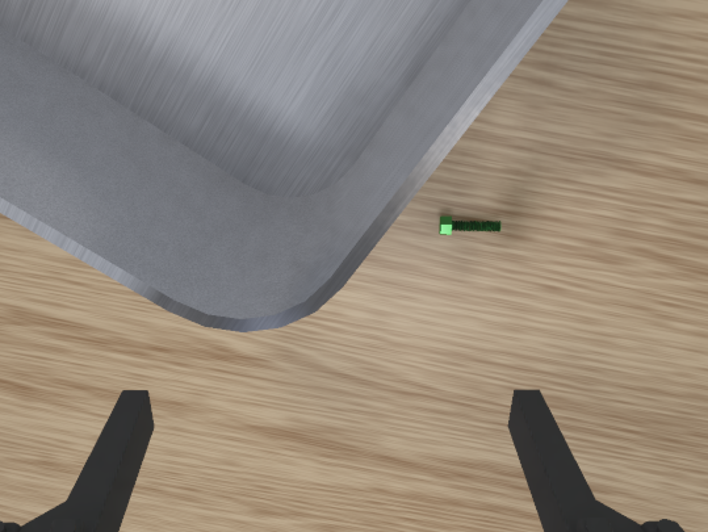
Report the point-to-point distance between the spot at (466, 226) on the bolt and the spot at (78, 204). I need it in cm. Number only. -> 13
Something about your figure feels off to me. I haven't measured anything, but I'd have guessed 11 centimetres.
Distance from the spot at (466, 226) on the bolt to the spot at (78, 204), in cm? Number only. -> 13
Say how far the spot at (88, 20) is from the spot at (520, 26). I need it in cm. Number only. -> 14
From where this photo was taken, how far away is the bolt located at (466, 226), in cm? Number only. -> 23
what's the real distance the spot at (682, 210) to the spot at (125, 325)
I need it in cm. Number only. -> 21
